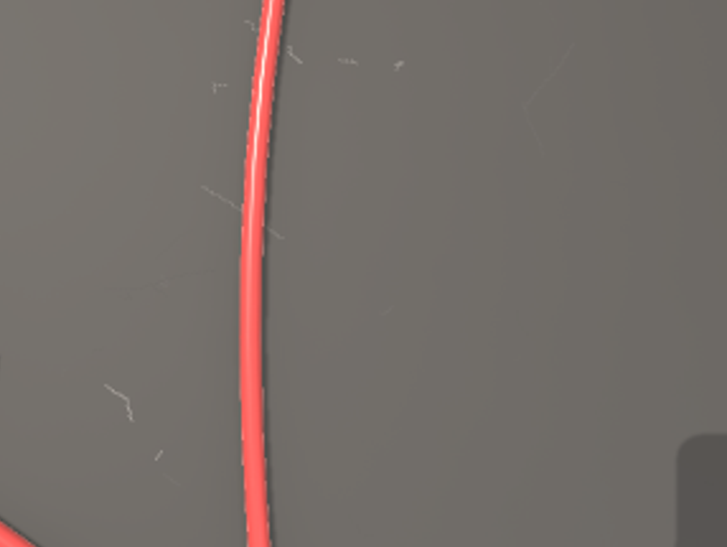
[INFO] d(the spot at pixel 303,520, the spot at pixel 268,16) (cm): 12.2
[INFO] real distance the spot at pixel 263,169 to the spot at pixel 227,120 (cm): 1.6
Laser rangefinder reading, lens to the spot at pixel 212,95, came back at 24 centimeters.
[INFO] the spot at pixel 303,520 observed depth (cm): 24.6
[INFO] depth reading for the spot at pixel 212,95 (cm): 24
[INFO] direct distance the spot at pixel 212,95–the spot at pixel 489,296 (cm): 8.4
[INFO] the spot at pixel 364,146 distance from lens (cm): 24.4
